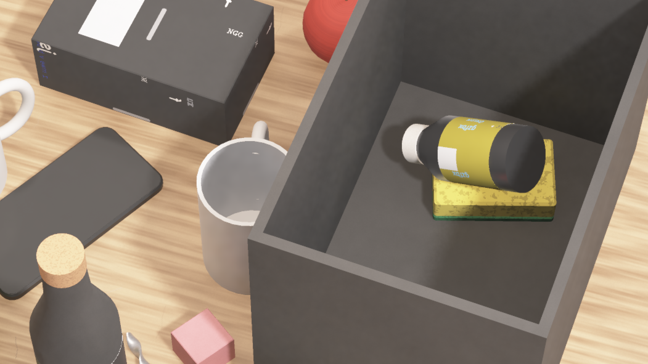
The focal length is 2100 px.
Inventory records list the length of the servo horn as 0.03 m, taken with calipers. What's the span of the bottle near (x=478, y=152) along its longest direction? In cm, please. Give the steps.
Depth ≈ 156.3 cm
Edges: (402, 141), (545, 162)
Size in the image = sqrt((545 - 402)^2 + (162 - 141)^2) = 145 px
Real size = depth * size in the image / focal length = 156.3 * 145 / 2100 = 10.8 cm
